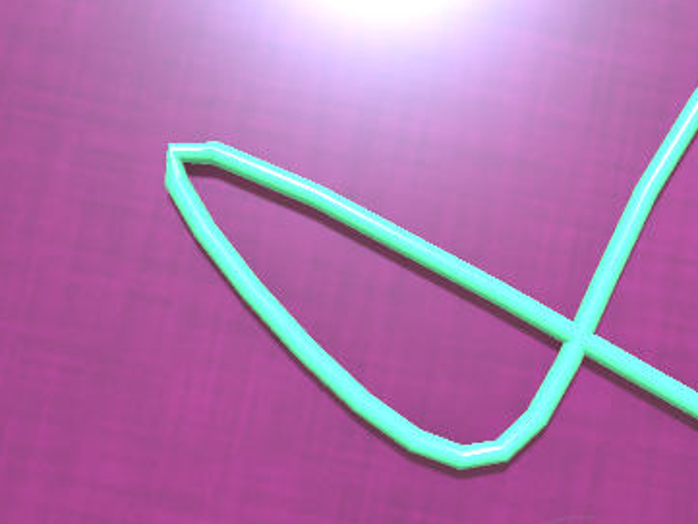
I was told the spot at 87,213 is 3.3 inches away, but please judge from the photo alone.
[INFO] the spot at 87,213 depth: 4.6 inches.
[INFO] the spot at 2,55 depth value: 4.7 inches.
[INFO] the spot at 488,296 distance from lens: 4.3 inches.
